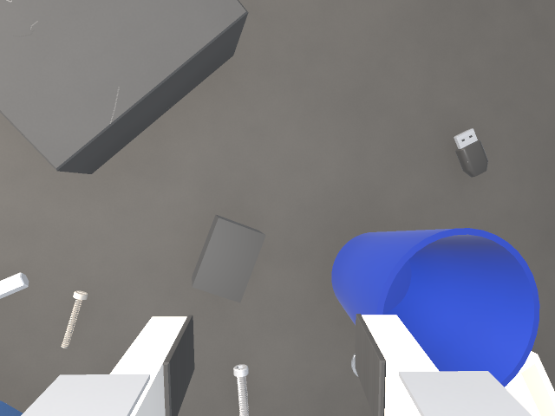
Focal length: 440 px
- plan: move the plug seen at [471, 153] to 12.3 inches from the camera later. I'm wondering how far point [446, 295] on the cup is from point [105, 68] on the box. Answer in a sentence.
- It comes to 8.7 inches.
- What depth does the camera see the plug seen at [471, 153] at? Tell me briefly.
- 11.6 inches.
